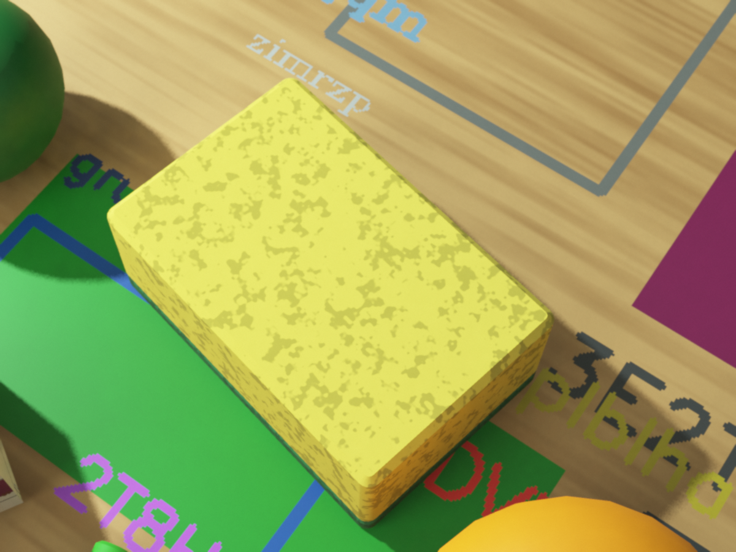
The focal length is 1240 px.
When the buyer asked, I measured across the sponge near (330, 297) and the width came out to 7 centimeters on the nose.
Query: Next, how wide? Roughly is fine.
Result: 7 centimeters.
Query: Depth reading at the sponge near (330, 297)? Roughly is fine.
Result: 30 centimeters.
